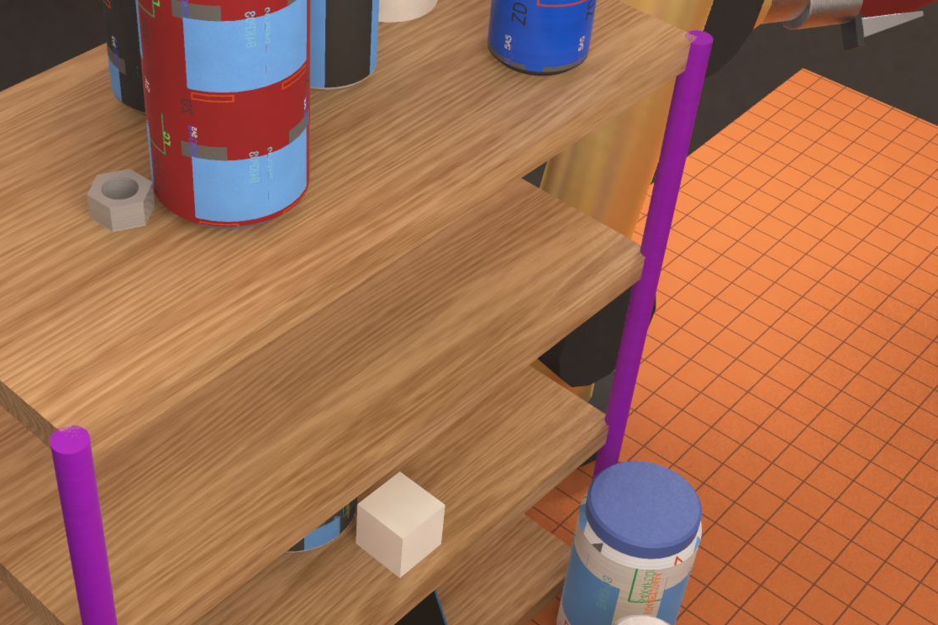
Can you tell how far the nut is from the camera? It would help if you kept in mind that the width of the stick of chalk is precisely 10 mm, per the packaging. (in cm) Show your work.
Real size ≈ 2.9 cm
Edges: (89, 206), (153, 194)
Apparent size = sqrt((153 - 89)^2 + (206 - 194)^2) = 65 px
Focal length ≈ 1420 px
Distance = focal length * real size / apparent size = 1420 * 2.9 / 65 = 63.4 cm
